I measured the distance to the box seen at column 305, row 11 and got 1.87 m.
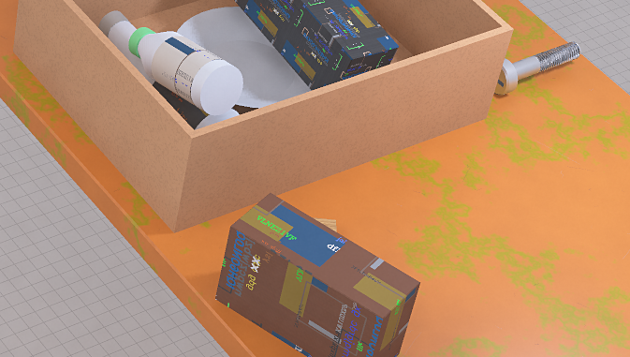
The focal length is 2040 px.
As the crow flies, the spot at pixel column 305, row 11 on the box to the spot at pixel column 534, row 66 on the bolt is 0.25 m.
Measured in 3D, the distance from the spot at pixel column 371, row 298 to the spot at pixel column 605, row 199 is 0.36 m.
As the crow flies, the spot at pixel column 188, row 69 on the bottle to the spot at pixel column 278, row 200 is 0.15 m.
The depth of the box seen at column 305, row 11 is 1.87 m.
